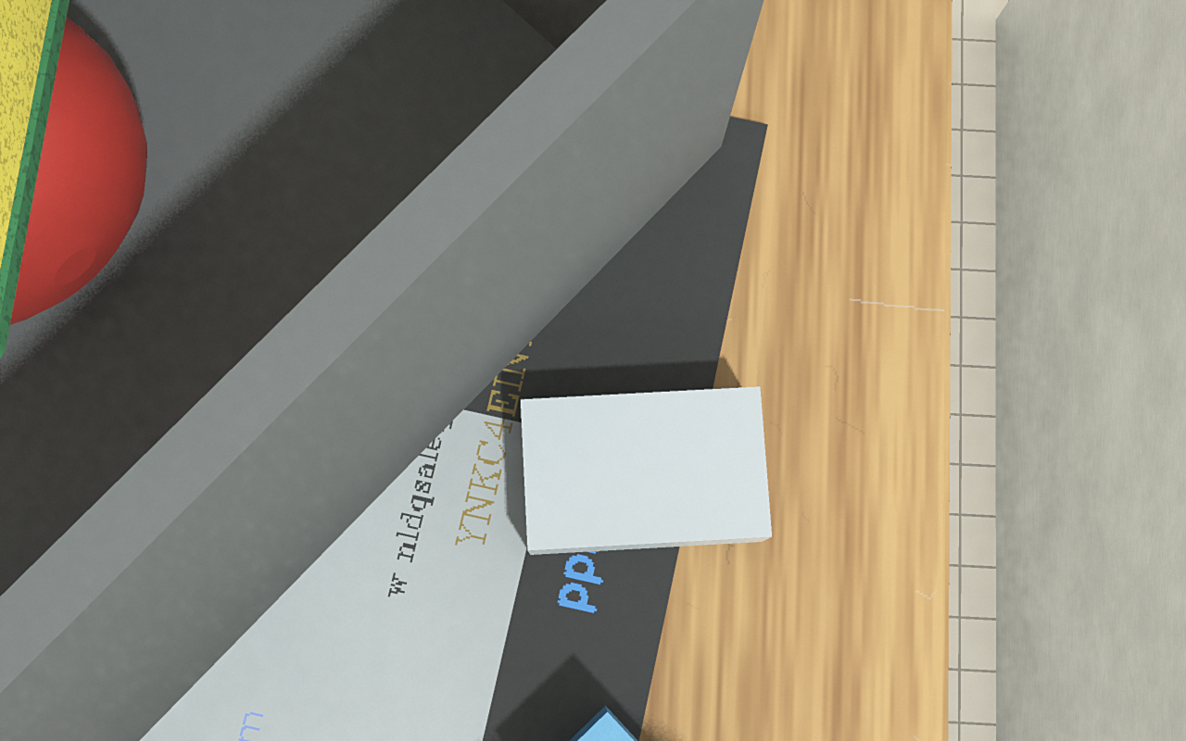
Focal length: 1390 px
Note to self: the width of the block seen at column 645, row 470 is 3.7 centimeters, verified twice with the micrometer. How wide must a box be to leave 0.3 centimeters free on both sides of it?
4.3 centimeters.
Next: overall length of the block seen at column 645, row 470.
5.8 centimeters.
